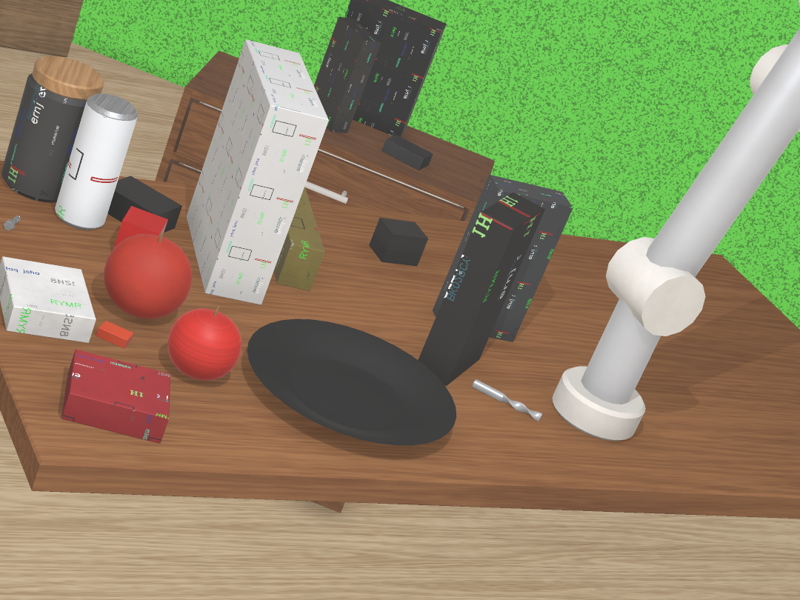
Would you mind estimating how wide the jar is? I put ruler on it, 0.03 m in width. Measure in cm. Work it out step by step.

Physical size: about 3.0 cm (given)
There's nothing to calculate: the width is 3.0 cm.
